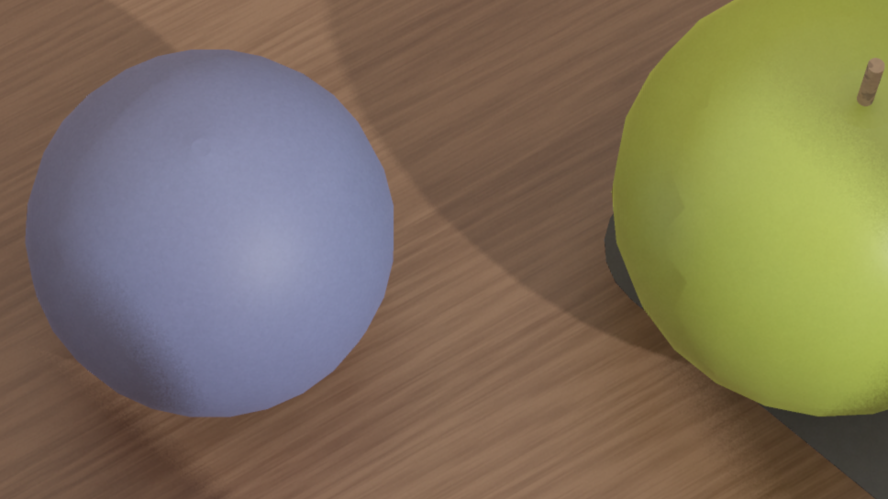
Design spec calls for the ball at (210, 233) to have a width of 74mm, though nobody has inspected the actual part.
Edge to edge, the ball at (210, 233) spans 57mm.
